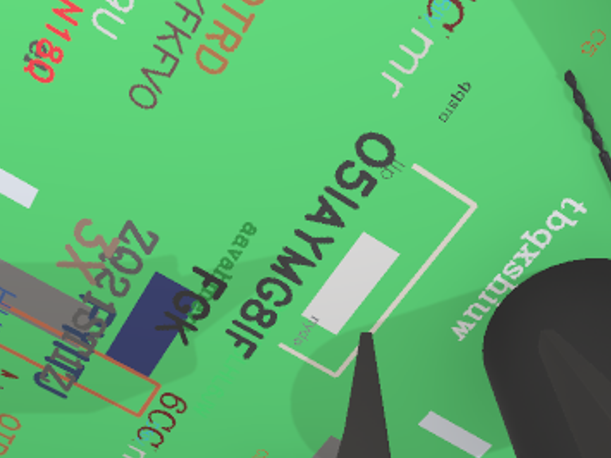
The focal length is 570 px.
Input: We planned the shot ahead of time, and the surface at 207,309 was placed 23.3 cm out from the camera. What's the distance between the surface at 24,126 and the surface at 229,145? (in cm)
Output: A string stretched from the surface at 24,126 to the surface at 229,145 would measure 7.4 cm.
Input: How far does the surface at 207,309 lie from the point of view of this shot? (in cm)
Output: The distance between the lens and the surface at 207,309 is 23.3 cm.
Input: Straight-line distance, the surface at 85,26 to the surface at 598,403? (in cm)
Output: Between the surface at 85,26 and the surface at 598,403, the distance is 18.4 cm.
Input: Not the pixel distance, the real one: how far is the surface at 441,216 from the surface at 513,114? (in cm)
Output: The Euclidean distance from the surface at 441,216 to the surface at 513,114 measures 4.4 cm.
